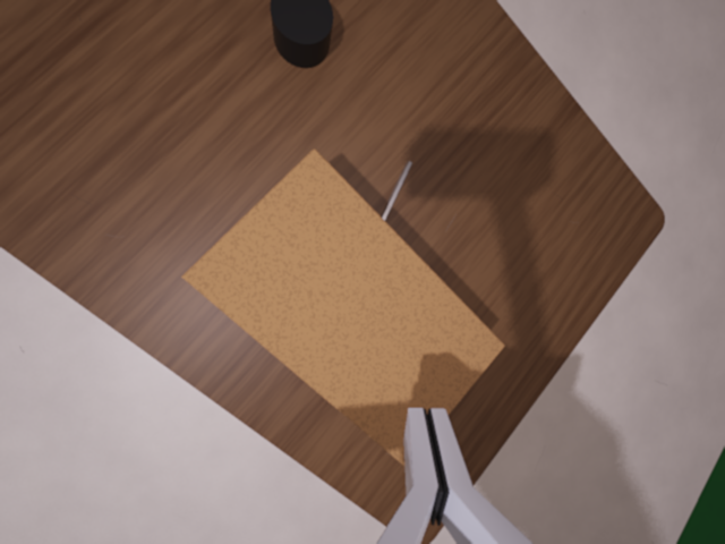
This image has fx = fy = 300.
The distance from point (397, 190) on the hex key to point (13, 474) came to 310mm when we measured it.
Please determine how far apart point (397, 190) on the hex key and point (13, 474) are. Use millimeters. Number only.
310
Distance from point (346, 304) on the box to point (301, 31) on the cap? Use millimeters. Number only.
174
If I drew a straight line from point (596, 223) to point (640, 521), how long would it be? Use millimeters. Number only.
296
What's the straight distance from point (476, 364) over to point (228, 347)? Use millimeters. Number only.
167
